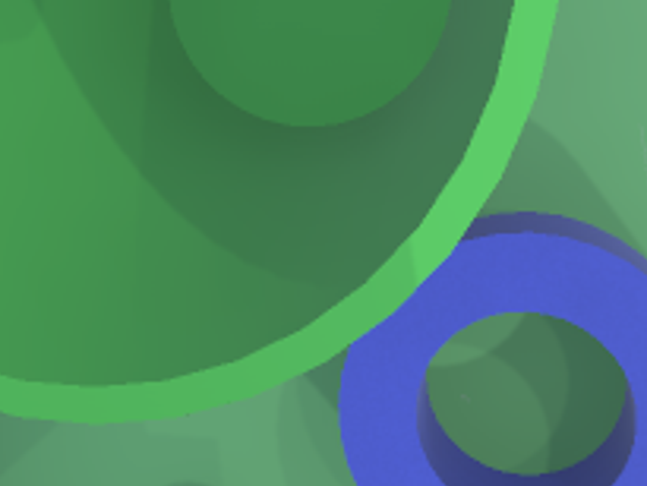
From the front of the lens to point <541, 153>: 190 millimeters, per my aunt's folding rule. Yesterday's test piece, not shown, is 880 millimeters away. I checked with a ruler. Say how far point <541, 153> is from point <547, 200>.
about 8 millimeters
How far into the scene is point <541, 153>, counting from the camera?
190 millimeters
